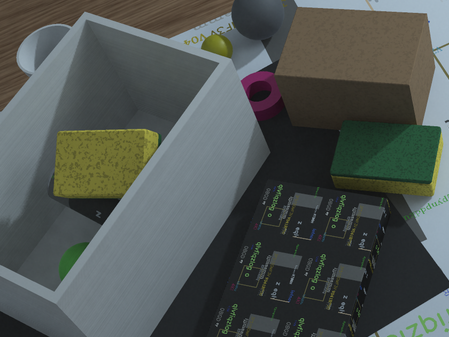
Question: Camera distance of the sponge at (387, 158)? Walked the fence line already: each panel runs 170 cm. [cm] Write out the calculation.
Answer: True span ~ 11.6 cm
Edges: (334, 152), (440, 162)
Span in pixels = sqrt((440 - 334)**2 + (162 - 152)**2) = 106 px
Focal length ~ 960 px
Depth = focal length * true span / span in pixels = 960 * 11.6 / 106 = 105.1 cm
